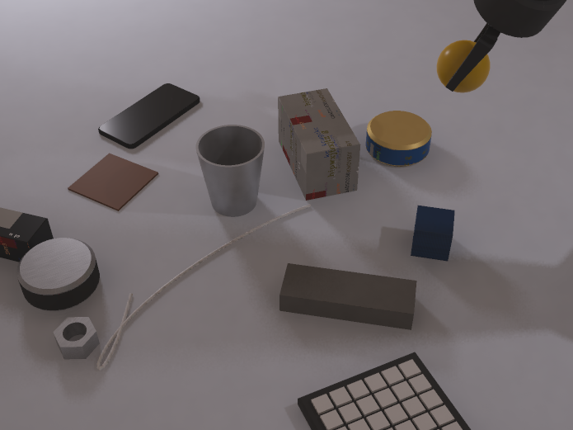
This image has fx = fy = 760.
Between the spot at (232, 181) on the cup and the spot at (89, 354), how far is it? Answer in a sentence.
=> The distance is about 0.25m.
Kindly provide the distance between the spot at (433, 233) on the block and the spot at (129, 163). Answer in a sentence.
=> It's about 0.411m.
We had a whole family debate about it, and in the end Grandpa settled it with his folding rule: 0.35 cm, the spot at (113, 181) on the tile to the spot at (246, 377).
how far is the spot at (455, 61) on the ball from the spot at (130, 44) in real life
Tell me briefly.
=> Somewhere around 0.596m.
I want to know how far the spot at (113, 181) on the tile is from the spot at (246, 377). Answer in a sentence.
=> I think there's been a mix-up: it looks like 0.35m, not 0.35 cm.
